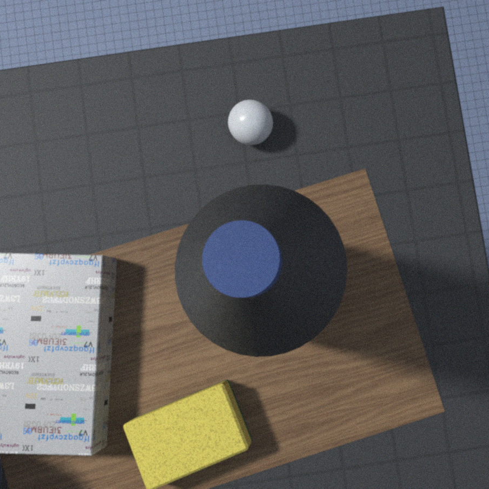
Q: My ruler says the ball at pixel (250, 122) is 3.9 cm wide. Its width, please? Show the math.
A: Actual size ≈ 3.9 cm (as stated)
No estimate is needed, so the answer is 3.9 cm.
